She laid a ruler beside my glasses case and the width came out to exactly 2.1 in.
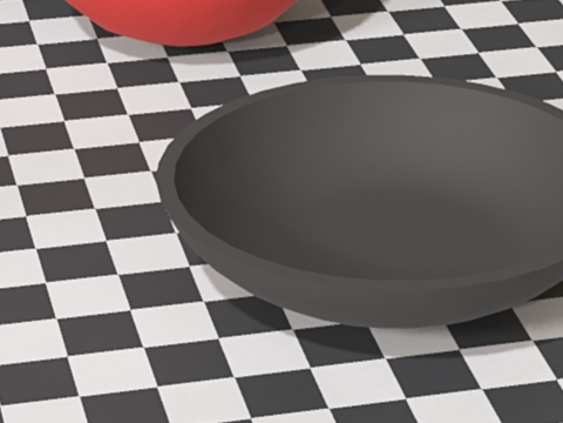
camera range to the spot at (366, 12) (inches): 20.2
